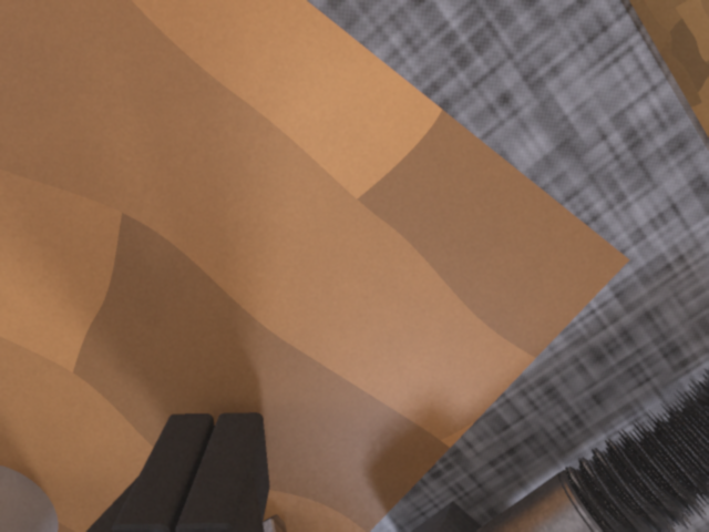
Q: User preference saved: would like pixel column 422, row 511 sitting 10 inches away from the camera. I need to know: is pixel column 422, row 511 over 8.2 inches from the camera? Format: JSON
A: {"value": false}
